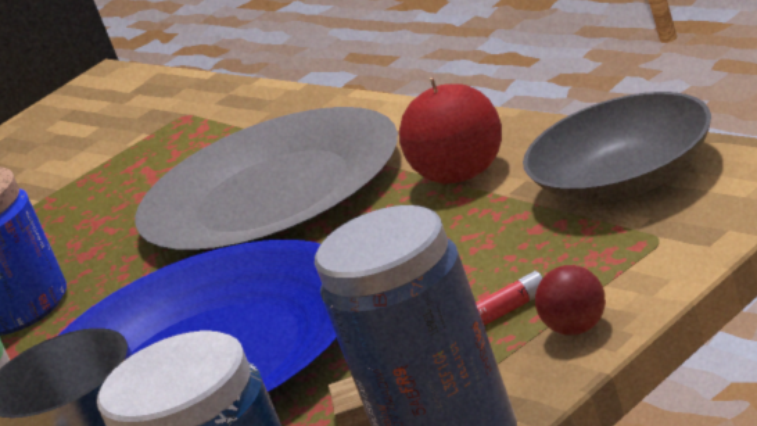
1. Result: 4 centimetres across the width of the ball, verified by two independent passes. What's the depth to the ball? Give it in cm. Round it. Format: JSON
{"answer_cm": 118}
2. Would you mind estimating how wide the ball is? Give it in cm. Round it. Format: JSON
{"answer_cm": 4}
